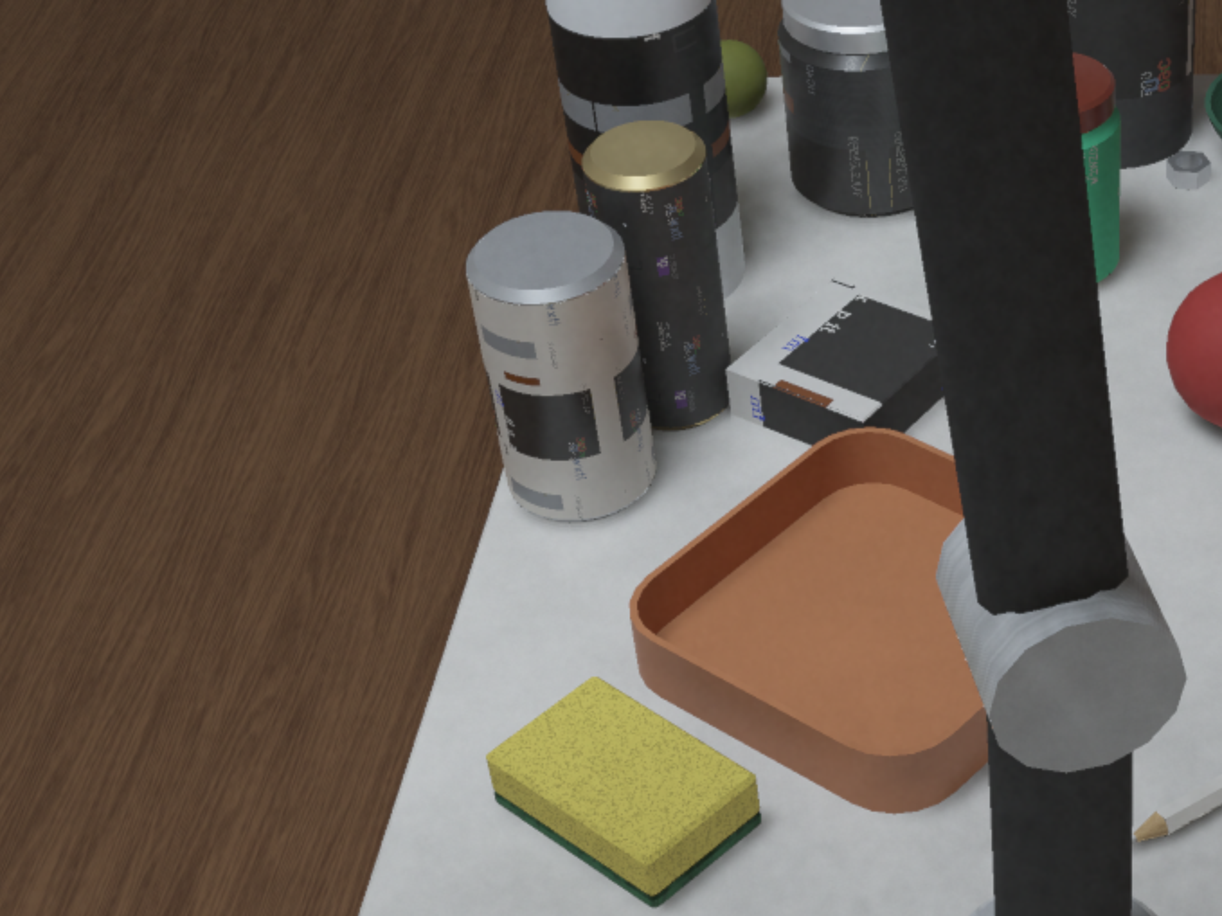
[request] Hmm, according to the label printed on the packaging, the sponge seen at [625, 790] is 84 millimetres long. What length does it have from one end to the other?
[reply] 84 millimetres.
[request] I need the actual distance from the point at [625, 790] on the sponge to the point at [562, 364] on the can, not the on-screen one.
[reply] Around 182 millimetres.
